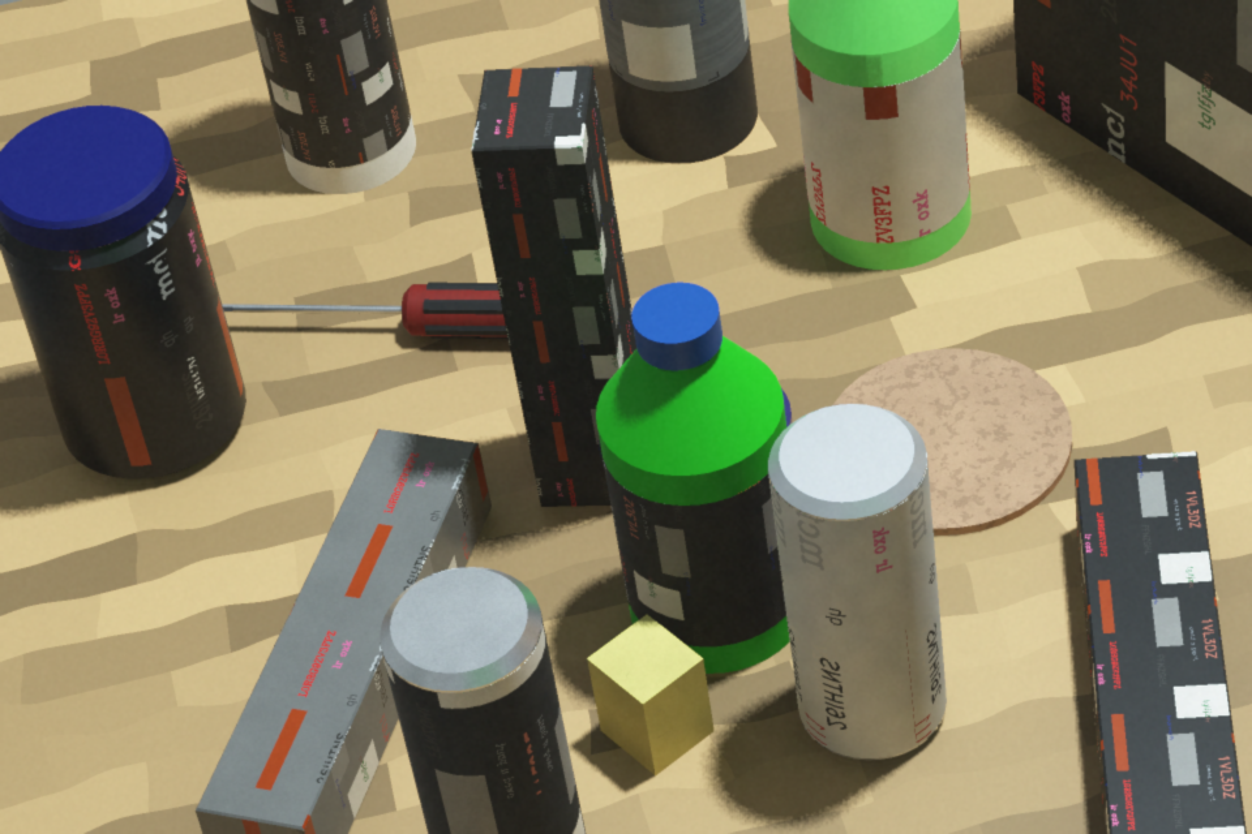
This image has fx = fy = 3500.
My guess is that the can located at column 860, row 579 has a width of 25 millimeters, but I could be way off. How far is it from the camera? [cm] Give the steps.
Physical size ≈ 5.2 cm
Opposite edges: (784, 589), (936, 574)
Size in pixels = √((936 − 784)² + (589 − 574)²) = 153 px
Depth = focal length × physical size ÷ size in pixels = 3500 × 5.2 ÷ 153 = 119.0 cm
